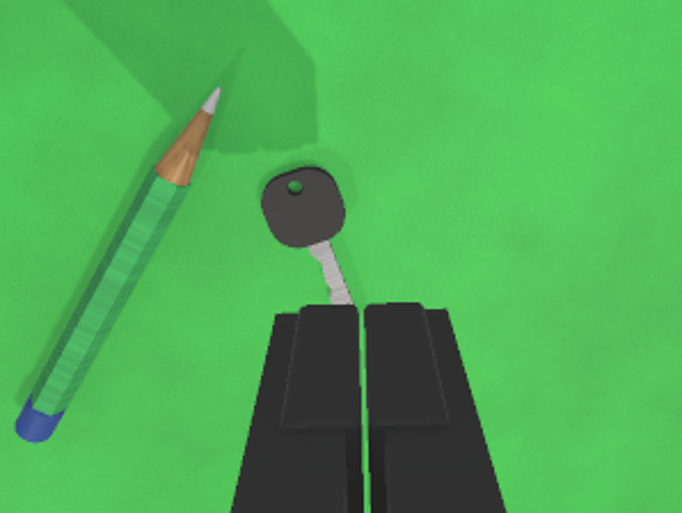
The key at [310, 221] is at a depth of 17 centimetres.
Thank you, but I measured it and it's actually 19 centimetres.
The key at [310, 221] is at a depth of 19 centimetres.
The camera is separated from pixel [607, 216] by 19.6 centimetres.
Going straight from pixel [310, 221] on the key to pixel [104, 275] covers 6.2 centimetres.
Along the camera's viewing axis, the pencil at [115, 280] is 18.9 centimetres out.
